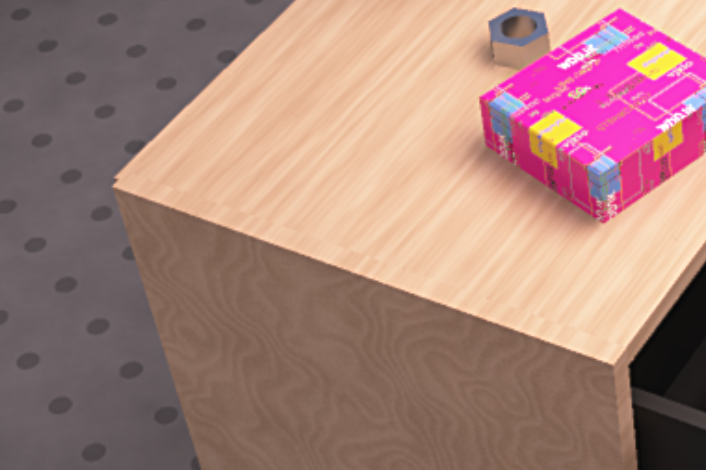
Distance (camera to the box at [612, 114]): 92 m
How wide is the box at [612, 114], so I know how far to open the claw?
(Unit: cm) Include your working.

92 m can't be right, so I'll go by the picture.
Distance ~ 91.9 cm
Opposite edges: (527, 170), (696, 53)
Size in the image = sqrt((696 - 527)**2 + (170 - 53)**2) = 206 px
Focal length ~ 2170 px
True size = distance * size in the image / focal length = 91.9 * 206 / 2170 = 8.7 cm
